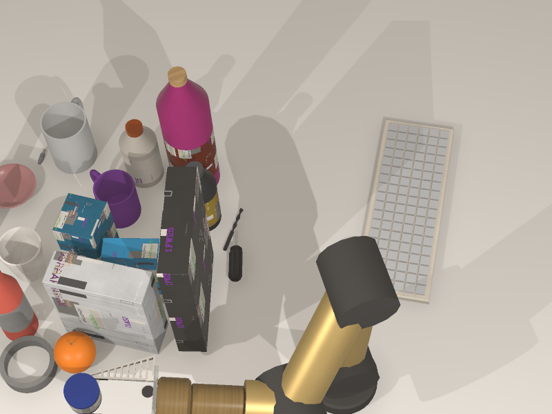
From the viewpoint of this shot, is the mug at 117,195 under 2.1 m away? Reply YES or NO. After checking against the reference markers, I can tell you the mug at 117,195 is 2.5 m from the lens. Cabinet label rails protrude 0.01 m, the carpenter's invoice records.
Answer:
NO
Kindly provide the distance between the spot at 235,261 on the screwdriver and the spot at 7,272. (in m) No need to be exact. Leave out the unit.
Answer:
0.5
